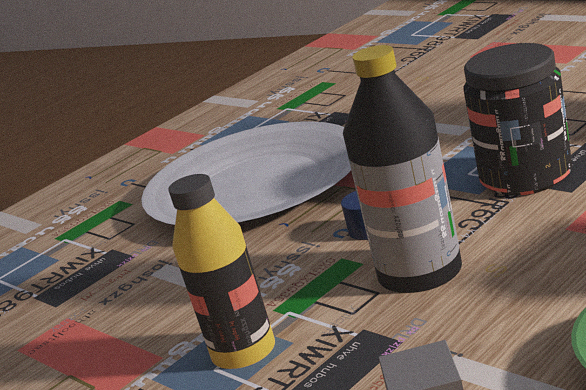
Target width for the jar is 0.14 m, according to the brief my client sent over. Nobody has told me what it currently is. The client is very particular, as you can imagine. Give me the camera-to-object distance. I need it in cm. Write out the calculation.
Real size ≈ 8.2 cm
Opposite edges: (470, 127), (565, 111)
Size in pixels = √((565 − 470)² + (127 − 111)²) = 96 px
Focal length ≈ 990 px
Distance = focal length × real size / size in pixels = 990 × 8.2 / 96 = 84.6 cm
